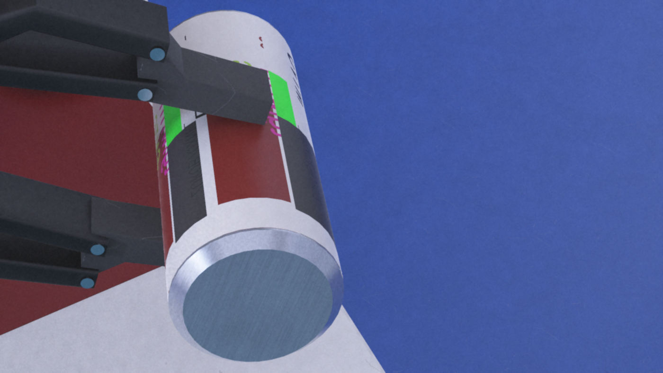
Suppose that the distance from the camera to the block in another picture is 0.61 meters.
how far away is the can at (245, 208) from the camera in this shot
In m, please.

0.42

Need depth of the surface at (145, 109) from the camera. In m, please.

0.65

